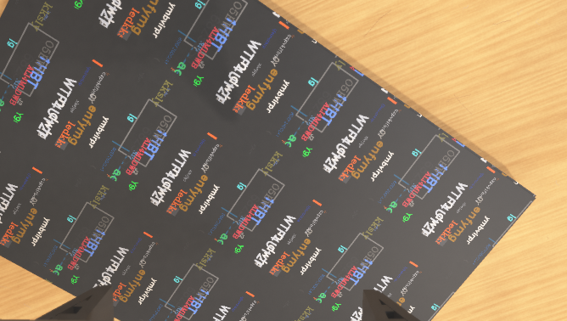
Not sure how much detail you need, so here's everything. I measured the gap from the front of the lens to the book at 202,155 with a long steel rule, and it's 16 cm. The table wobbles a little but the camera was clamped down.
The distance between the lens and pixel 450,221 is 17 cm.
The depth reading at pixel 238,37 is 15 cm.
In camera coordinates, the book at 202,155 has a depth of 16 cm.
